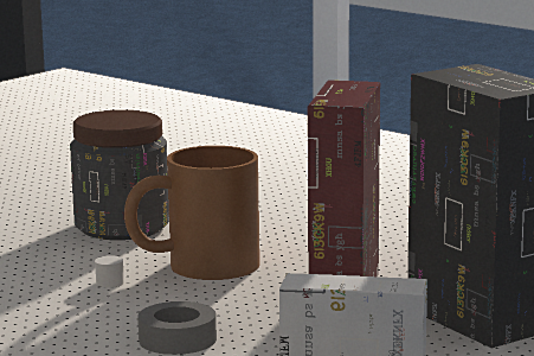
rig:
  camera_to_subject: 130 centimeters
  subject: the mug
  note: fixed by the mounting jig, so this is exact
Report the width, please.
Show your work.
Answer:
Depth ≈ 130.0 cm (your figure)
Endpoints: (124, 212), (258, 212)
Apparent size = 258 - 124 = 134 px
Focal length ≈ 1640 px
Physical size = depth × apparent size / focal length = 130.0 × 134 / 1640 = 10.6 cm
